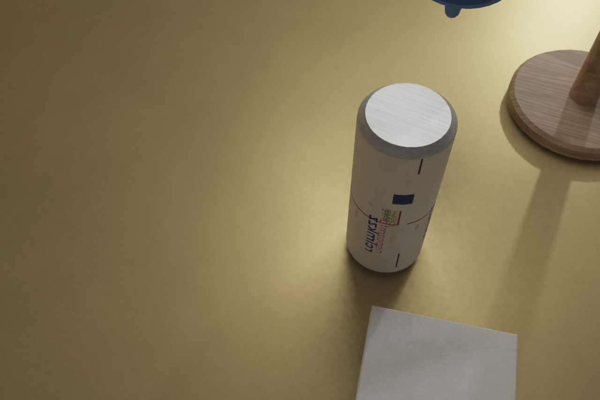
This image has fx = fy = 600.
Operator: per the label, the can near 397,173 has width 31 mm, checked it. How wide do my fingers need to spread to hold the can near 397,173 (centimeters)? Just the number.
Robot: 3.1
